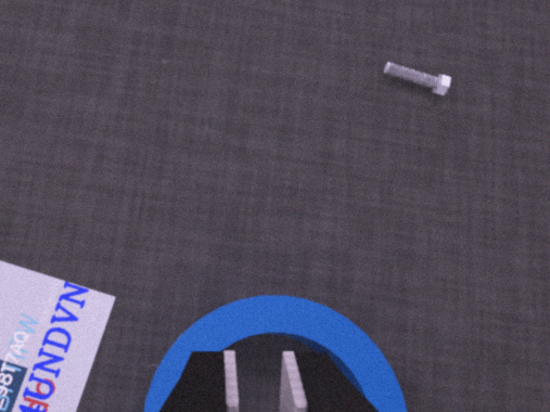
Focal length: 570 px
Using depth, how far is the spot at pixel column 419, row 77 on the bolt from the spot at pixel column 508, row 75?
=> approx 5.4 cm
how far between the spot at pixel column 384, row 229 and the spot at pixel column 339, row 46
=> They're about 9.7 cm apart.
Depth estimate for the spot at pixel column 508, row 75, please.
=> The depth is 31.1 cm.
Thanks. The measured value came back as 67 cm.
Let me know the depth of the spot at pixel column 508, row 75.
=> 67 cm, as you mentioned.
